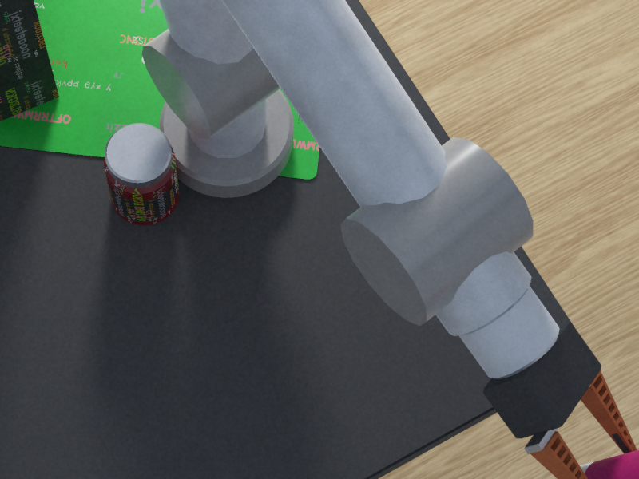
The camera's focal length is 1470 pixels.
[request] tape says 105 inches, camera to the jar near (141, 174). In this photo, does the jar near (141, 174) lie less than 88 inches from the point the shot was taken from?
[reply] no
